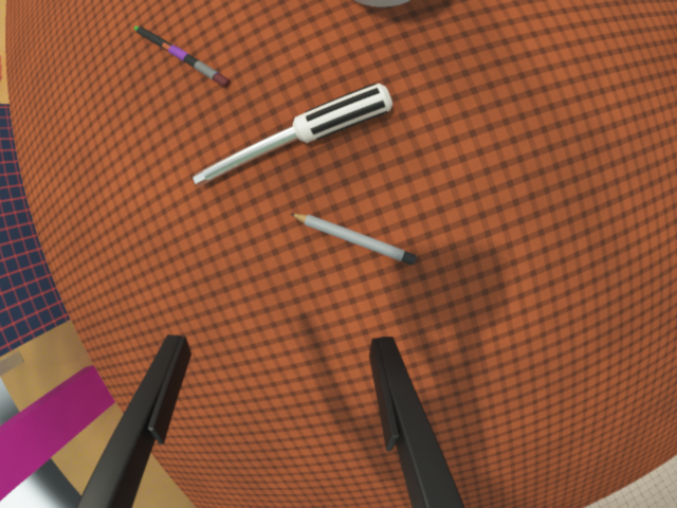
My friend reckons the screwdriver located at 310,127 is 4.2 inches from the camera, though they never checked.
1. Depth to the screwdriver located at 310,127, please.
The depth of the screwdriver located at 310,127 is 7.4 inches.
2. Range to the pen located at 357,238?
The pen located at 357,238 has a depth from the camera of 8.4 inches.
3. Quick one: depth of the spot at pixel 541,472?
In camera coordinates, the spot at pixel 541,472 has a depth of 9.6 inches.
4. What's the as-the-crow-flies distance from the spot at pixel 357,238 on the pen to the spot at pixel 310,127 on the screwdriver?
In the real scene, the spot at pixel 357,238 on the pen and the spot at pixel 310,127 on the screwdriver are separated by 3 inches, point to point.
